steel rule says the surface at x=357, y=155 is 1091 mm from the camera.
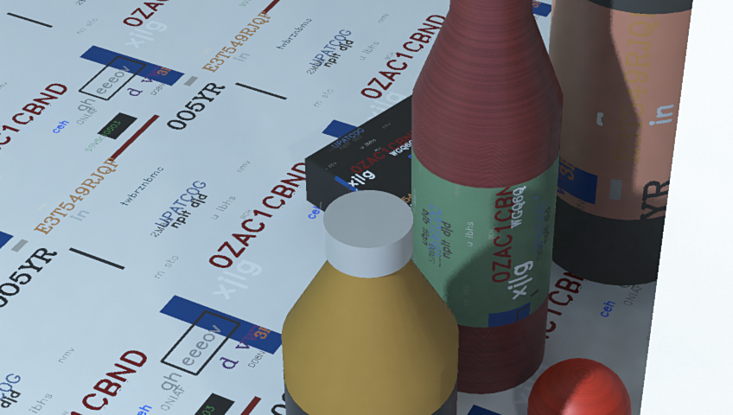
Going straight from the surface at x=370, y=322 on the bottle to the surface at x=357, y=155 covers 350 mm.
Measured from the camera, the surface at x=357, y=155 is 1091 mm away.
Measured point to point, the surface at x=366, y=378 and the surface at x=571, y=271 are 326 mm apart.
